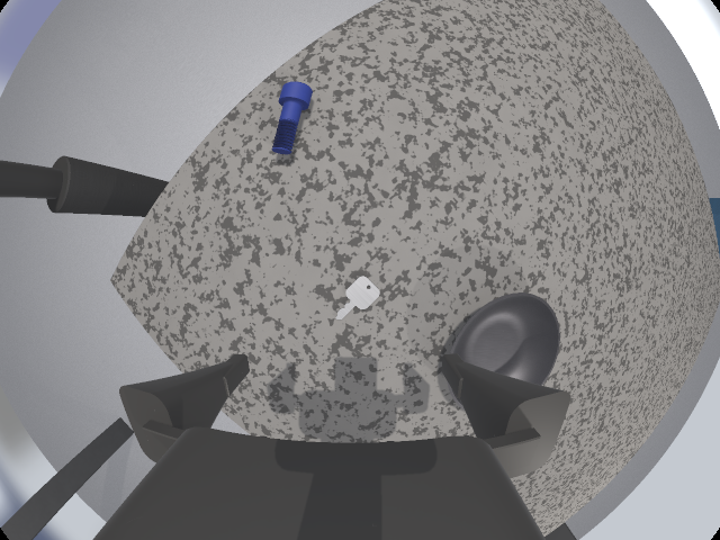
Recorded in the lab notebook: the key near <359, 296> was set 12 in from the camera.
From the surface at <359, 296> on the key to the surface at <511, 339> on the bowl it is 8 in.
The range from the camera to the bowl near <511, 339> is 12 in.
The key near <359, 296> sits 12 in from the camera.
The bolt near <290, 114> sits 10 in from the camera.
